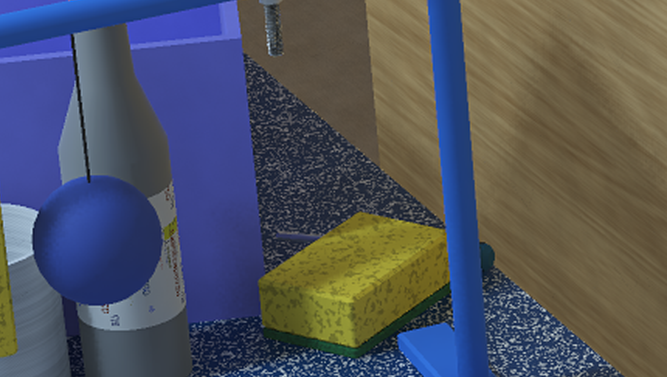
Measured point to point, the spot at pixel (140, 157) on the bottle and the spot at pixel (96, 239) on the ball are 0.14 m apart.
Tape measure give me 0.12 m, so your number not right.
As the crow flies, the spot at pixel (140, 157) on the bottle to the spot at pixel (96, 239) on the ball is 0.12 m.
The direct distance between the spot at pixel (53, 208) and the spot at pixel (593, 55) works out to 0.7 m.
